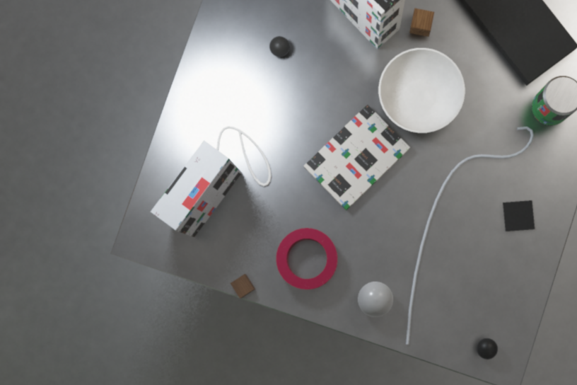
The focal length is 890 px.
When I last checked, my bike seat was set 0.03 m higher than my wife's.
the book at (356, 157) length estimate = 0.17 m.
